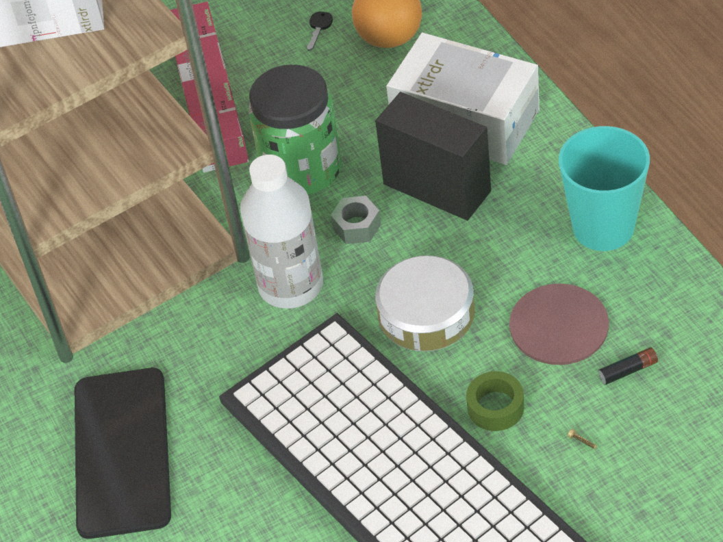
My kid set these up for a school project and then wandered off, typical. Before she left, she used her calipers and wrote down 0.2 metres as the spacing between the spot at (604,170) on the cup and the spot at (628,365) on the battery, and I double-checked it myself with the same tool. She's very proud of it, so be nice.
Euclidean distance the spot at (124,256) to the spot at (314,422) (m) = 0.3
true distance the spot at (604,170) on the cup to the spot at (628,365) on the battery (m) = 0.2
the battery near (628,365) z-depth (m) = 1.6
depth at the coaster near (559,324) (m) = 1.6
